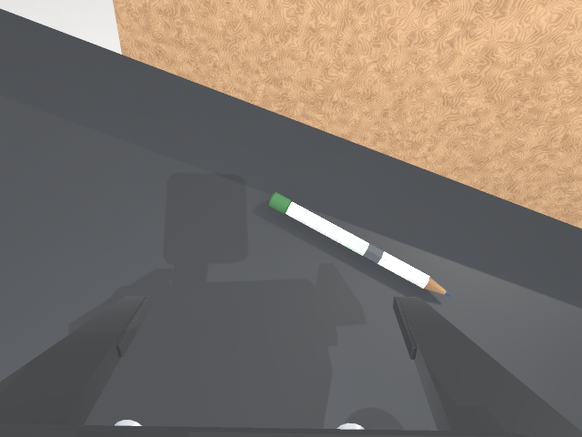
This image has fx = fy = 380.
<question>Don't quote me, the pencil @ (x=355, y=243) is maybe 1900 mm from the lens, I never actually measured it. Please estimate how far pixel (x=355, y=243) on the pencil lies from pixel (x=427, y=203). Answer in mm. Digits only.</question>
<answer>71</answer>
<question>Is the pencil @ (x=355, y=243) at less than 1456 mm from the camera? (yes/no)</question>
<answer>Yes.</answer>
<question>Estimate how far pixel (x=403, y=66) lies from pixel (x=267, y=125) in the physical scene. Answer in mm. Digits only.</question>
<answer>356</answer>
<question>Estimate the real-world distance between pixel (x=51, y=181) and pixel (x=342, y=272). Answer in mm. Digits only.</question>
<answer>161</answer>
